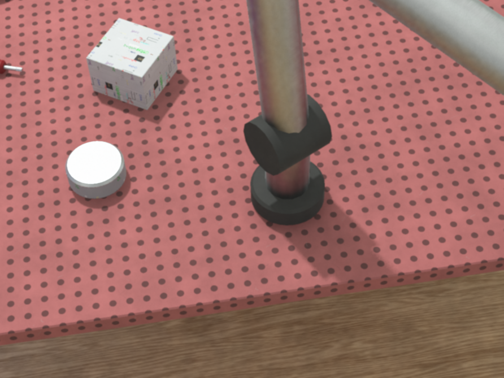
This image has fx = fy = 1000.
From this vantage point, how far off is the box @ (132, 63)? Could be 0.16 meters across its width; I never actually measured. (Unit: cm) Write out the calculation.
True size ~ 13.0 cm
Opposite edges: (94, 49), (171, 77)
Size in pixels = sqrt((171 - 94)**2 + (77 - 49)**2) = 82 px
Distance = focal length * true size / size in pixels = 1000 * 13.0 / 82 = 158.5 cm
